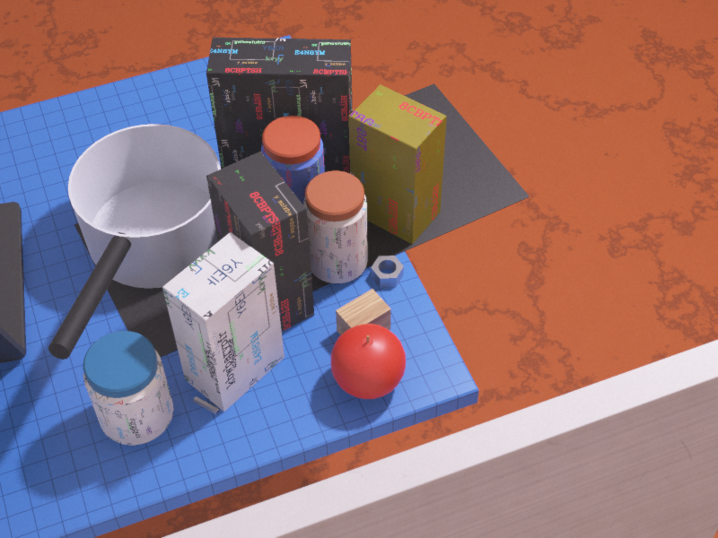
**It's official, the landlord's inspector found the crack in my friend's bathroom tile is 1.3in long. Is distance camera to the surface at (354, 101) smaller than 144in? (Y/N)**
Y

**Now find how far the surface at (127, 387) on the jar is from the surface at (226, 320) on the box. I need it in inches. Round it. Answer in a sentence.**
Measured point to point, the surface at (226, 320) on the box and the surface at (127, 387) on the jar are 5in apart.

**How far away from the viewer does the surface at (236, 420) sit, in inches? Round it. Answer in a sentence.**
The camera is separated from the surface at (236, 420) by 47in.

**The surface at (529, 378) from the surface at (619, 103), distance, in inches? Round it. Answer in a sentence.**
Between the surface at (529, 378) and the surface at (619, 103), the distance is 29in.

